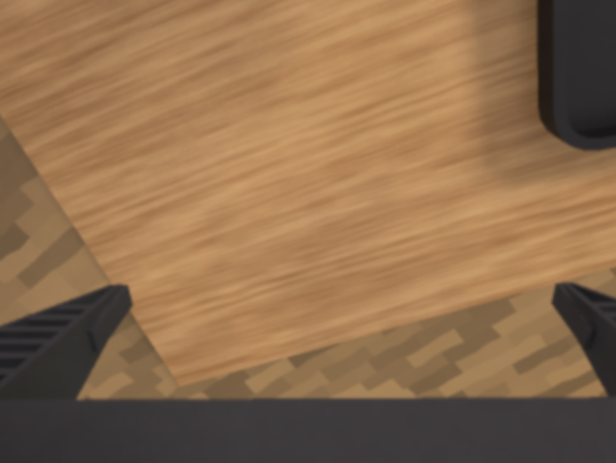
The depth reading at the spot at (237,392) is 272 mm.
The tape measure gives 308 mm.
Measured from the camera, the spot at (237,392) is 308 mm away.
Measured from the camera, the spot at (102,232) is 262 mm away.
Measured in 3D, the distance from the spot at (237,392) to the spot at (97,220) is 141 mm.
